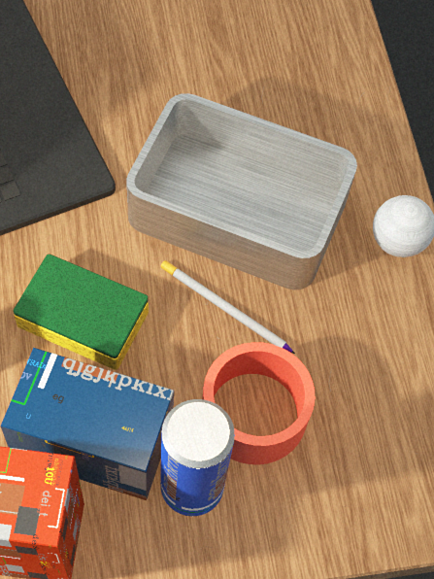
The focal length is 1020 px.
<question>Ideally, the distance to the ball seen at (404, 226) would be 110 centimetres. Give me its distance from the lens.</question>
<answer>92.6 centimetres</answer>
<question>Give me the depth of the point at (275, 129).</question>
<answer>96.1 centimetres</answer>
